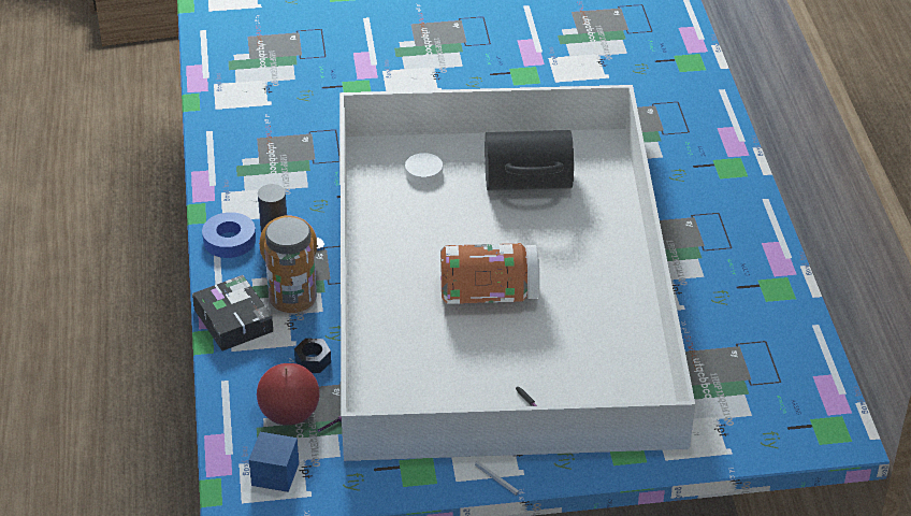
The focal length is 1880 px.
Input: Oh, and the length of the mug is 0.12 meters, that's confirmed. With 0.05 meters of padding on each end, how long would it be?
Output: 0.22 meters
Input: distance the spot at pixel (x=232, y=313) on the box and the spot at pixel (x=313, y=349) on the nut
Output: about 0.11 meters
